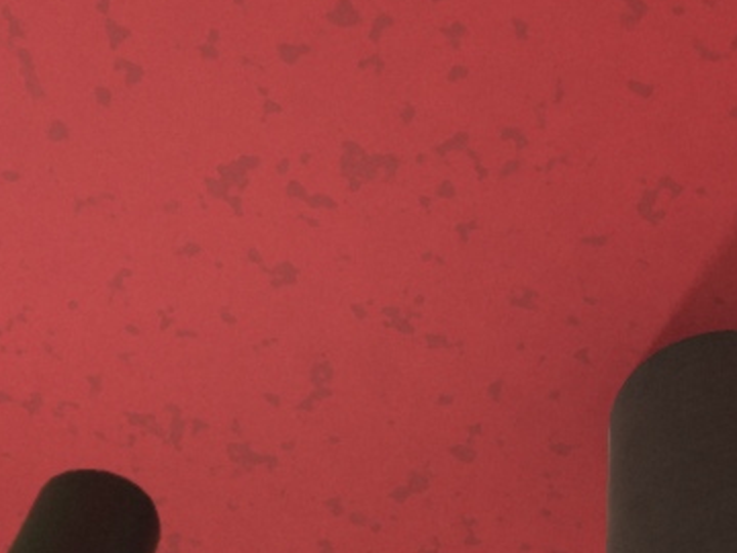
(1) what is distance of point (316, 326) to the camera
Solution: 23.5 cm
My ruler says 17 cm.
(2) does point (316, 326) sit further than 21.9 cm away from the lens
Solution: no
